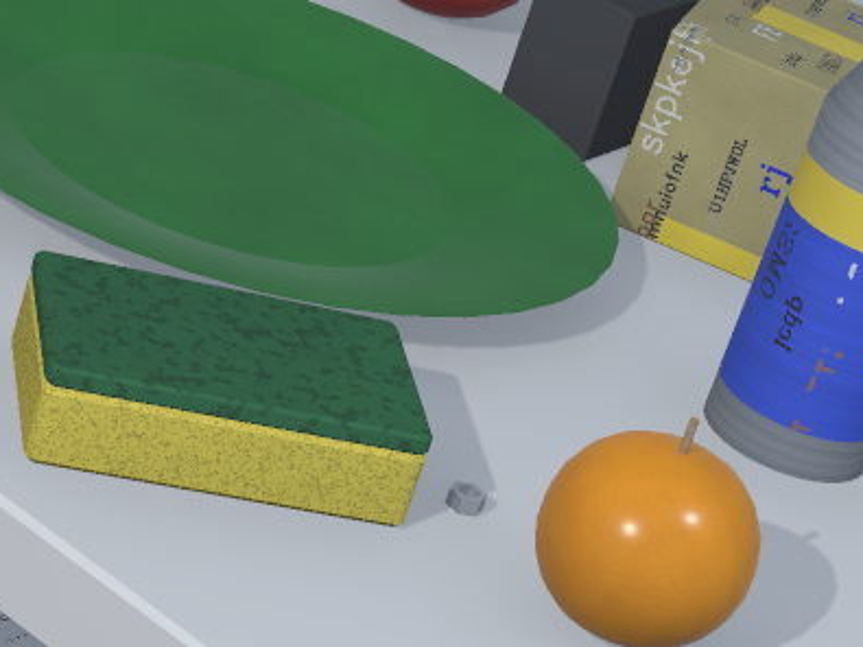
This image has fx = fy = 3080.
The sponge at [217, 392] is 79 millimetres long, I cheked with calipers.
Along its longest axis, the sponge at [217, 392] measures 79 millimetres.
